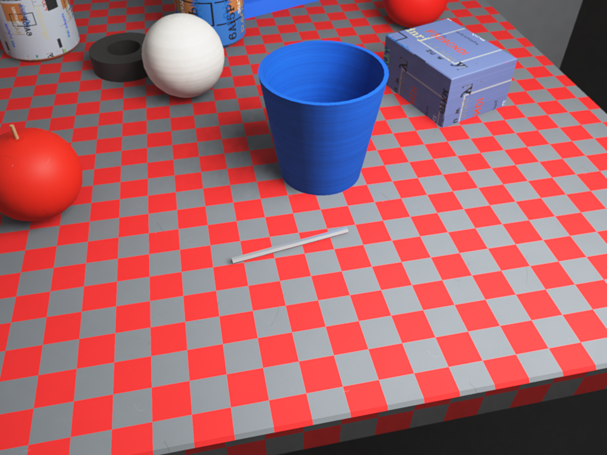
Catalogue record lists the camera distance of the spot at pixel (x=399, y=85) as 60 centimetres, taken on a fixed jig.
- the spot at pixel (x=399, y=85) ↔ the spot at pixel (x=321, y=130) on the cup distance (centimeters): 20.5
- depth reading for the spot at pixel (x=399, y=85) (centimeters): 60
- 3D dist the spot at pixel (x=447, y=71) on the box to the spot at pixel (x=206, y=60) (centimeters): 23
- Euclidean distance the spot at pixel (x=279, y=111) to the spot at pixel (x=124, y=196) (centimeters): 15.7
